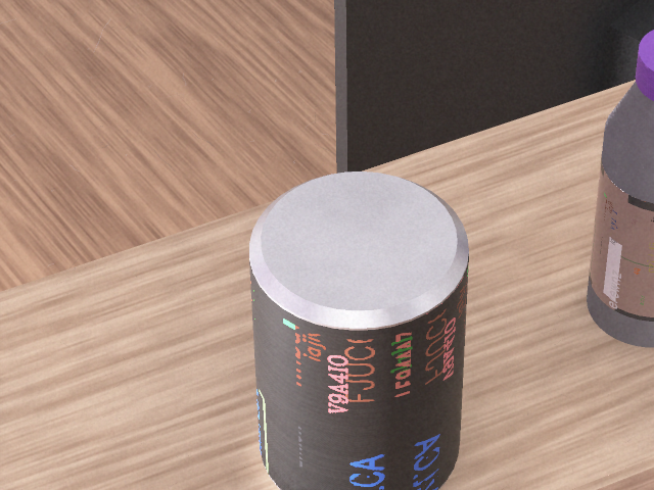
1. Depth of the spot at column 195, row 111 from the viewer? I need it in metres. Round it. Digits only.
1.73
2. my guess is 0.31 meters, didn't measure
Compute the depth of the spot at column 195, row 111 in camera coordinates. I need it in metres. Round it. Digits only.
1.73
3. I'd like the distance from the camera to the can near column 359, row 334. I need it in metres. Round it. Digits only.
0.7
